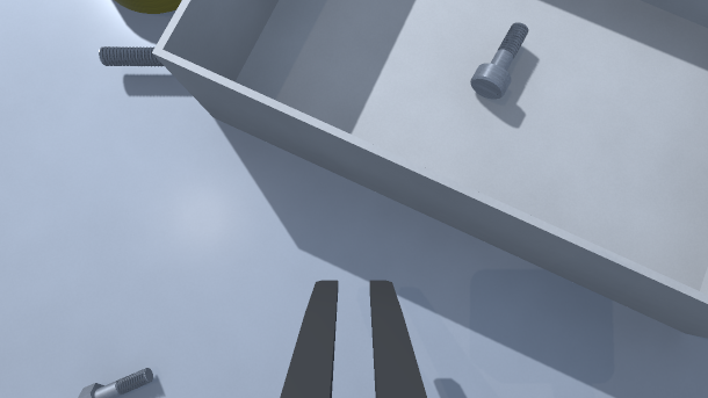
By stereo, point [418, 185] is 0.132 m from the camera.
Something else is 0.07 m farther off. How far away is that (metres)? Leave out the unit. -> 0.202
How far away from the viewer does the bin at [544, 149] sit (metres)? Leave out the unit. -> 0.176
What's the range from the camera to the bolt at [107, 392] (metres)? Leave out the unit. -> 0.155
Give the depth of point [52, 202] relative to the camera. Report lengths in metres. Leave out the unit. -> 0.173
